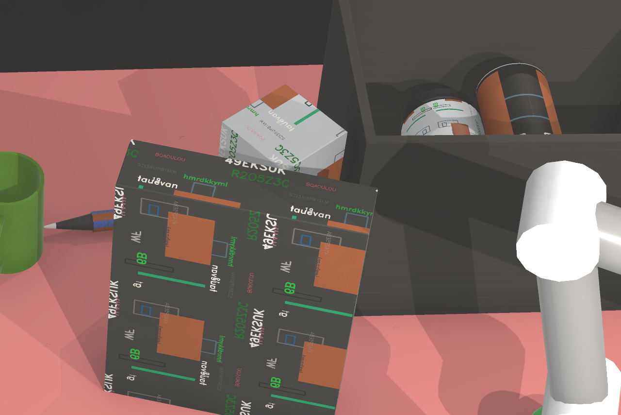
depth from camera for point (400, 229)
1.8 m
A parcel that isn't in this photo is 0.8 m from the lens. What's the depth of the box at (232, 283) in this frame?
1.6 m
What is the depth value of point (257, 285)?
1.6 m
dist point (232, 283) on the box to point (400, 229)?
0.2 m
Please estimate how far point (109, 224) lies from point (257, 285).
0.3 m
